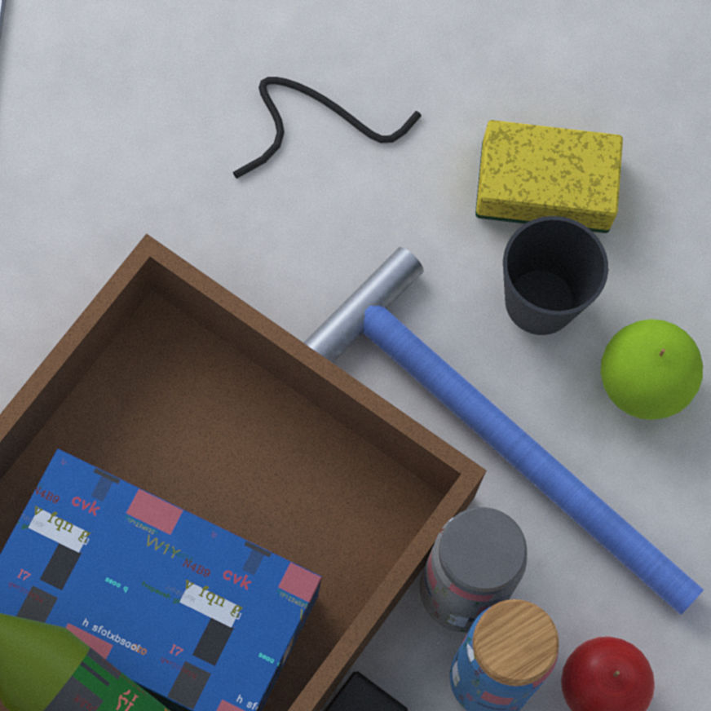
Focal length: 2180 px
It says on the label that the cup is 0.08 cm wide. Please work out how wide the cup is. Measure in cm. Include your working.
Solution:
0.08 cm can't be right, so I'll go by the picture.
Depth ≈ 159.9 cm
Opposite edges: (503, 275), (607, 275)
Span in pixels = 607 − 503 = 104 px
True span = depth × span in pixels / focal length = 159.9 × 104 / 2180 = 7.6 cm
